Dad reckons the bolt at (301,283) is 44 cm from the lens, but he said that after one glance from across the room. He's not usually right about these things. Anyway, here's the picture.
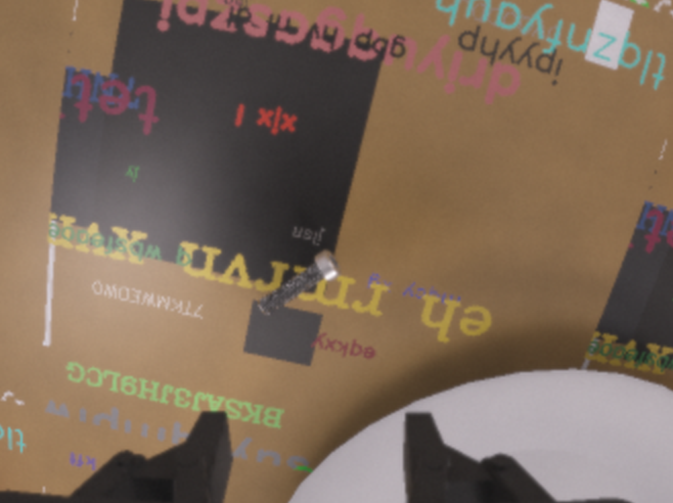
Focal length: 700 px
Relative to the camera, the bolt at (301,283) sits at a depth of 22 cm.
